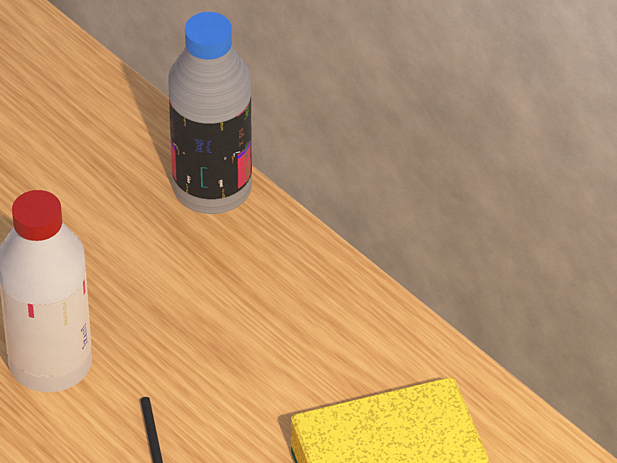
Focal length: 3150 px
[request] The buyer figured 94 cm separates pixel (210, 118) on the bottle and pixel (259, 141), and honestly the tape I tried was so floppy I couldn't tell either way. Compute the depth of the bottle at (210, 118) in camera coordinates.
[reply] 204 cm
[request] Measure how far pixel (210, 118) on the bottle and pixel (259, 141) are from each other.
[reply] 71 cm
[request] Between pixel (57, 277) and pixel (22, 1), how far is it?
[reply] 36 cm
